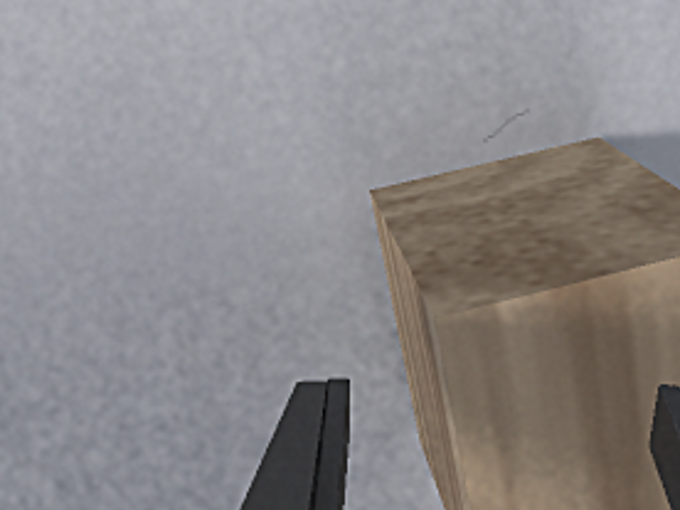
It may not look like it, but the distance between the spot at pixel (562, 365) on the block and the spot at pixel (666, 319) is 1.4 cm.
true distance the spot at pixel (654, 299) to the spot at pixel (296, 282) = 6.5 cm
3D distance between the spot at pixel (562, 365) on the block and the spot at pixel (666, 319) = 1.4 cm
